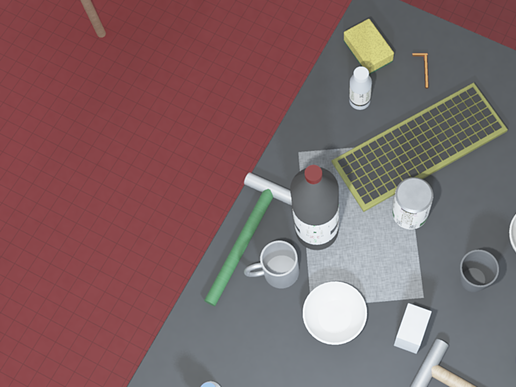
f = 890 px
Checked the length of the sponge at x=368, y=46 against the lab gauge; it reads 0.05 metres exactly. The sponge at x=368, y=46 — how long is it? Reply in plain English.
I'll go with the given 0.05 metres.
